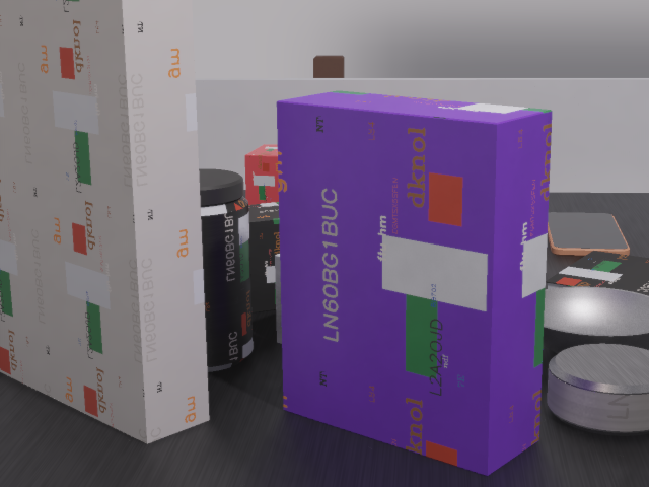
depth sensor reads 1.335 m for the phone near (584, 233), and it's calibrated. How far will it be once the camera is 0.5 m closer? 0.835 m.
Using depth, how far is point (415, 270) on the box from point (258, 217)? 0.354 m.
